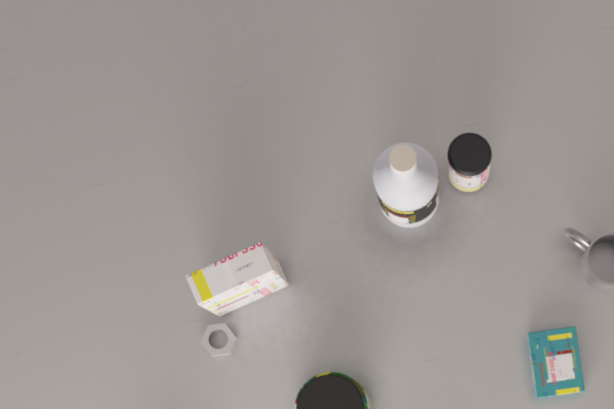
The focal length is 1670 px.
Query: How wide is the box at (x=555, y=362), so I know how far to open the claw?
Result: Approx. 0.06 metres
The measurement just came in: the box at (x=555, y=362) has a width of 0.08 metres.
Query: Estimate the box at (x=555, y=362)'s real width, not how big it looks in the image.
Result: 0.08 metres
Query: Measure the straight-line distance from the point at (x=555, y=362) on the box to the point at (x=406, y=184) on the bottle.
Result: Approx. 0.43 metres
